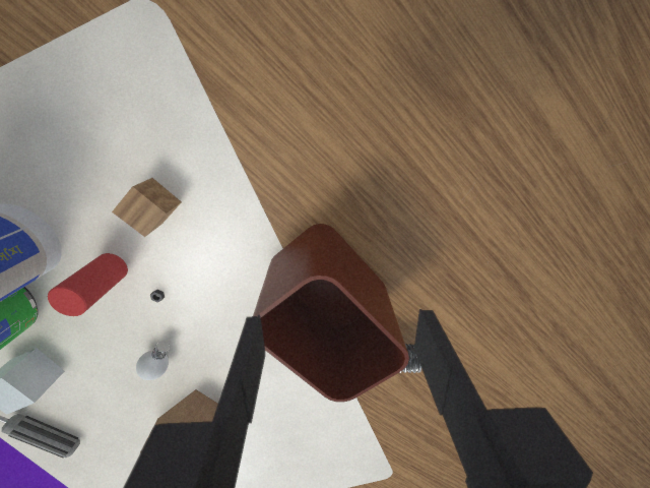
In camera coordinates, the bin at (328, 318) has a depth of 0.281 meters.
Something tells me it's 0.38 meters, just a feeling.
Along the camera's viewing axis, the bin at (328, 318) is 0.281 meters out.
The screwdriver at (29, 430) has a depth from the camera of 0.329 meters.
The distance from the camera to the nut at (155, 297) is 0.271 meters.
